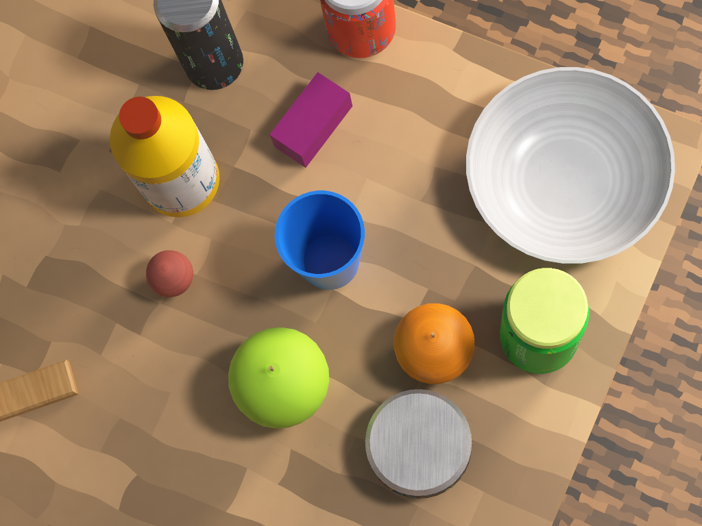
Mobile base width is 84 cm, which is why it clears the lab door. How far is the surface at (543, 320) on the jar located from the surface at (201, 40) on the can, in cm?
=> 35.7
